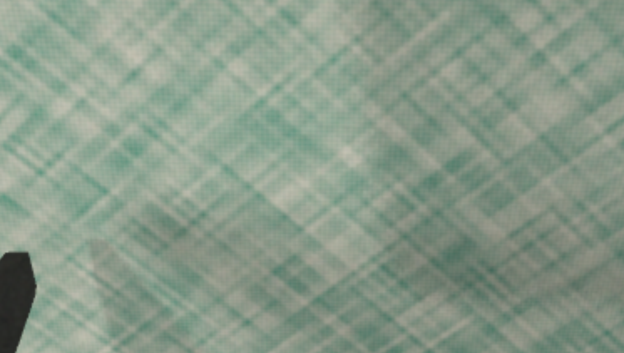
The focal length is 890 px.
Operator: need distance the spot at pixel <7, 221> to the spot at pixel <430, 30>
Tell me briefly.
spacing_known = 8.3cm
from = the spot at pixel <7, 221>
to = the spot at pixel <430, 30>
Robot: According to the information above, 8.3cm.
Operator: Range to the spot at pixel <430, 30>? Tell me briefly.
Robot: That's 13.8cm.
